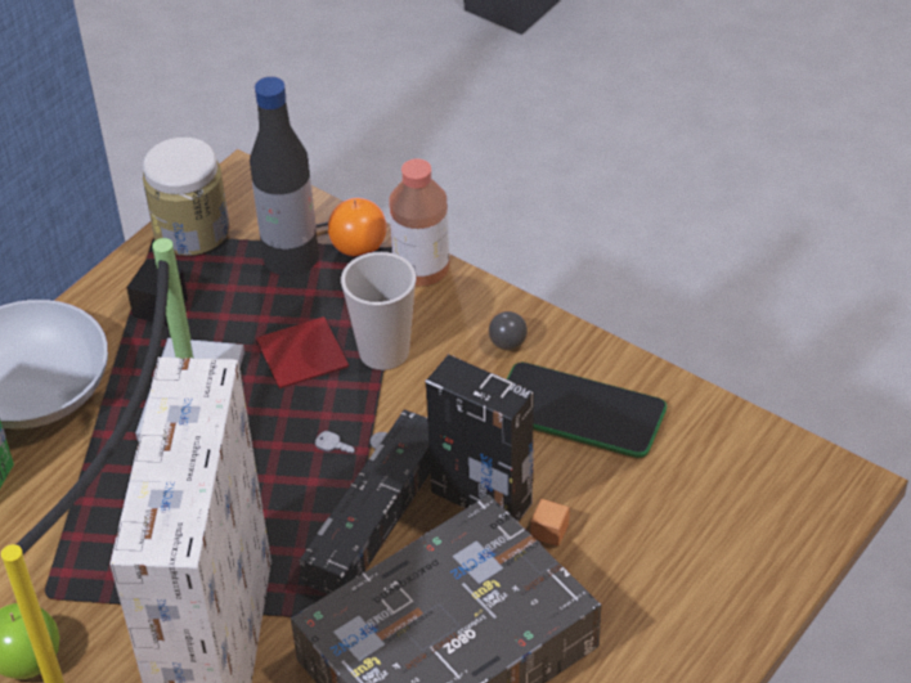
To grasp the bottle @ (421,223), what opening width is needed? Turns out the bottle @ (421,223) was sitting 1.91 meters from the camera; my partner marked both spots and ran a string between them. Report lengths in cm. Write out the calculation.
Depth ≈ 191.0 cm (from the question)
Edges: (391, 223), (446, 221)
Apparent span = √((446 − 391)² + (223 − 221)²) = 55 px
Focal length ≈ 1870 px
Actual span = depth × apparent span / focal length = 191.0 × 55 / 1870 = 5.6 cm
